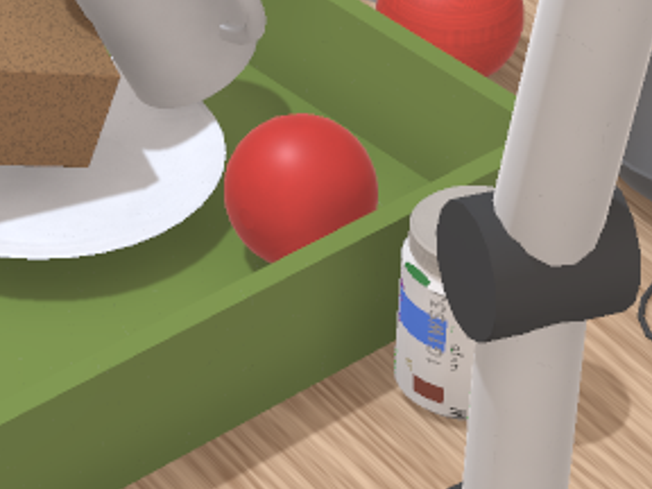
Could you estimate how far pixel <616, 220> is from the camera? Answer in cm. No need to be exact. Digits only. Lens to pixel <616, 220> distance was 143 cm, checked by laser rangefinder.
143
